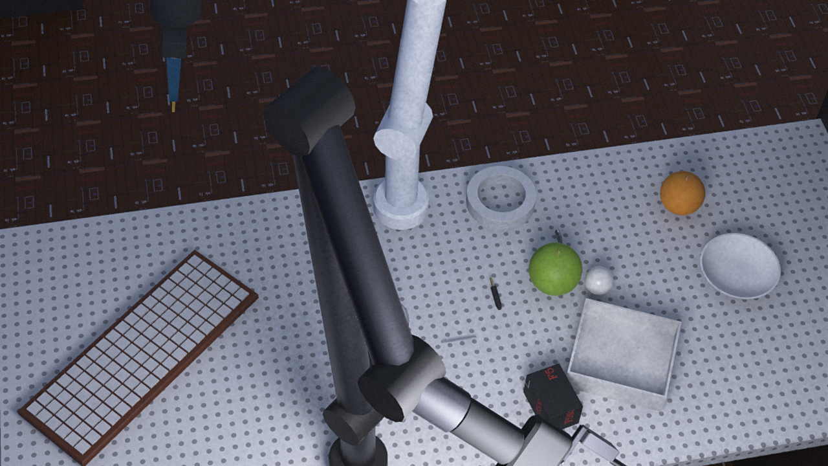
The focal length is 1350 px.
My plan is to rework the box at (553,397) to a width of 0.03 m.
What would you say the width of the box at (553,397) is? About 0.07 m
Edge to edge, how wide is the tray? About 0.15 m
